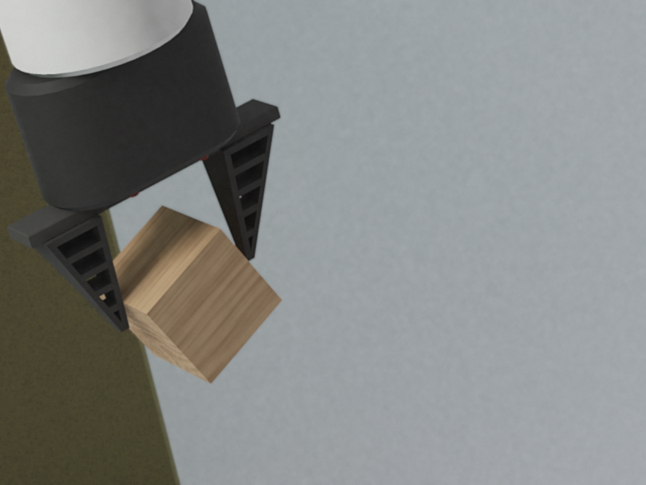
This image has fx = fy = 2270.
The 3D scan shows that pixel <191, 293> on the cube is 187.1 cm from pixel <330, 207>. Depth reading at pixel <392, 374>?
approximately 244.3 cm

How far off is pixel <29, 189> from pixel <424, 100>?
approximately 98.8 cm

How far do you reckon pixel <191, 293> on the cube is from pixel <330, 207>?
187.1 cm

